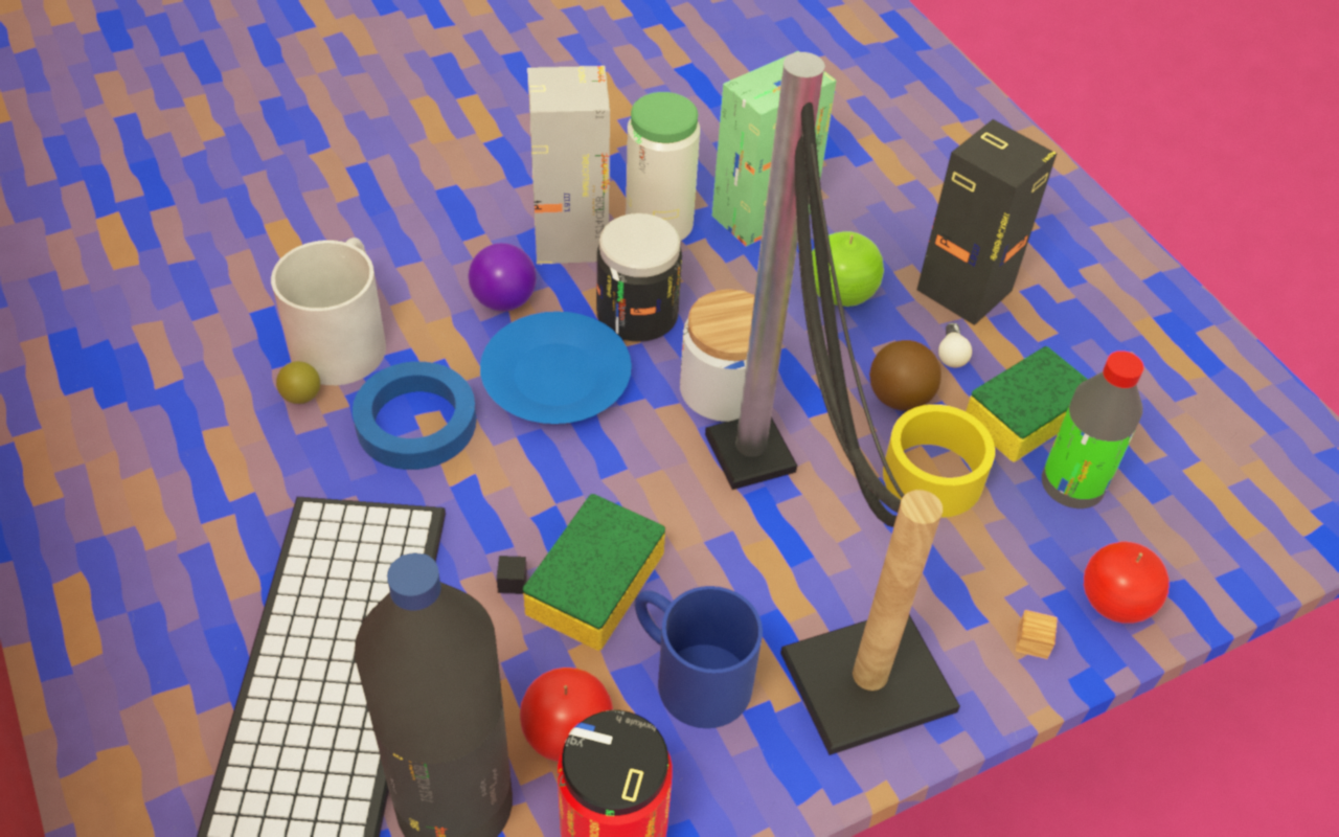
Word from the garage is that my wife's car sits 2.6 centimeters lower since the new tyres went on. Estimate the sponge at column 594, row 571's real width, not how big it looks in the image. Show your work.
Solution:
Distance ≈ 114.2 cm
Opposite edges: (554, 544), (635, 596)
Size in pixels = √((635 - 554)² + (596 - 544)²) = 96 px
Focal length ≈ 1380 px
True size = distance · size in pixels / focal length = 114.2 · 96 / 1380 = 7.9 cm
